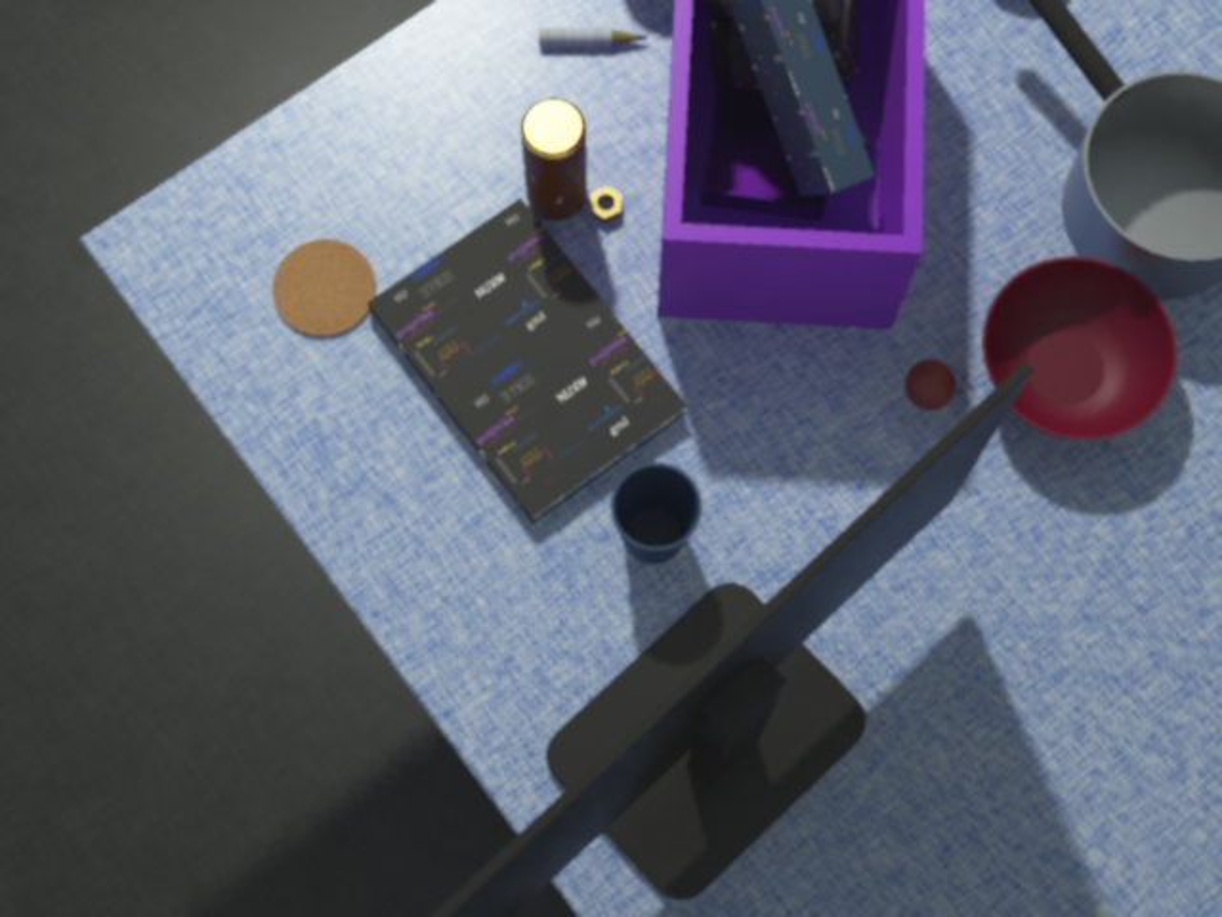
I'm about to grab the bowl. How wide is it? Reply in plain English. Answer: My estimate is 0.16 m.
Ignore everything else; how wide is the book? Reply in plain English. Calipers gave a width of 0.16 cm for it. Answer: I think there's been a mix-up: it looks like 0.16 m, not 0.16 cm.
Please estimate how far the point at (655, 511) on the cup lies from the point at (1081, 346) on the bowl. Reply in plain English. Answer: Around 0.39 m, point to point.
